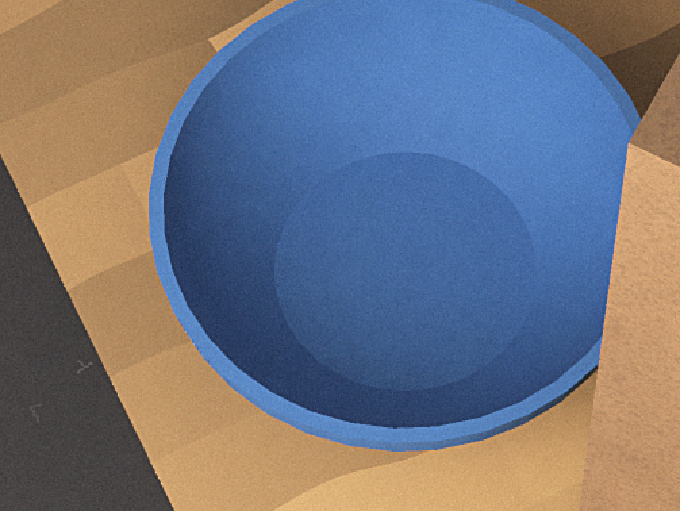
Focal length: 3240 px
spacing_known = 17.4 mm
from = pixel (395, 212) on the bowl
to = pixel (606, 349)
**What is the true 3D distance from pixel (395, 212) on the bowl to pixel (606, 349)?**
17.4 mm can't be right. It looks like about 17.4 cm.

